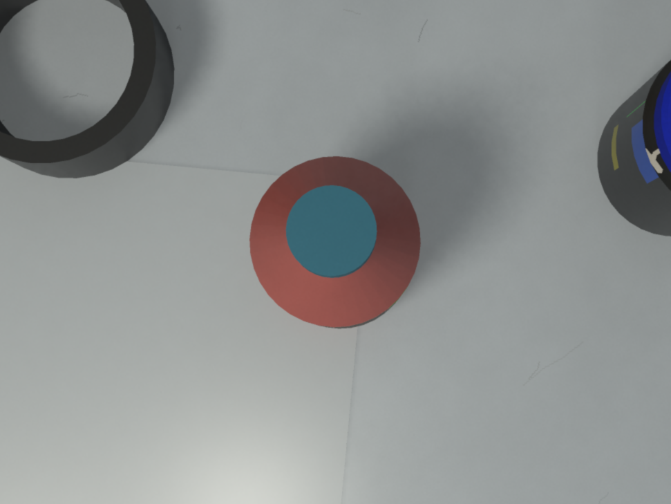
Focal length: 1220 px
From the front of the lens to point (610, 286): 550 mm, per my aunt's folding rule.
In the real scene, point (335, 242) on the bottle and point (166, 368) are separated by 176 mm, point to point.
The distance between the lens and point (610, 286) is 550 mm.
